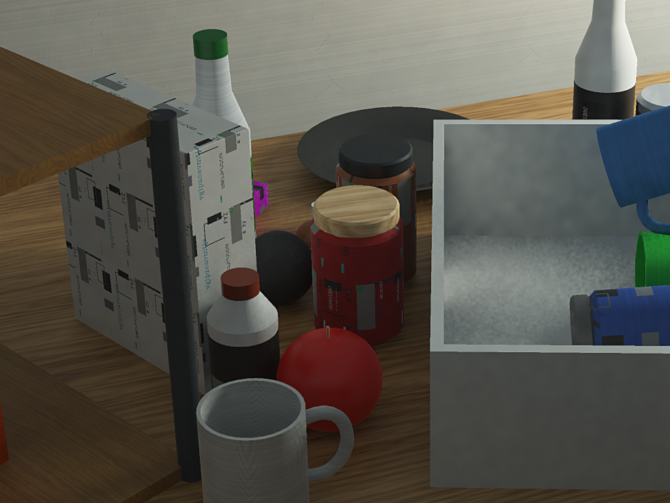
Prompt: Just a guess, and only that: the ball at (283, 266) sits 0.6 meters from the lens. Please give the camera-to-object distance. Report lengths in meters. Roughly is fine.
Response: 1.4 meters

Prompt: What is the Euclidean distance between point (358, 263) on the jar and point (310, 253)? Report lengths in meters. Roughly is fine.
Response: 0.1 meters

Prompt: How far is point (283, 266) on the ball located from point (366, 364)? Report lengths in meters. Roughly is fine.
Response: 0.2 meters

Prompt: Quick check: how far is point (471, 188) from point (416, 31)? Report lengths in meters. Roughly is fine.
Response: 0.4 meters

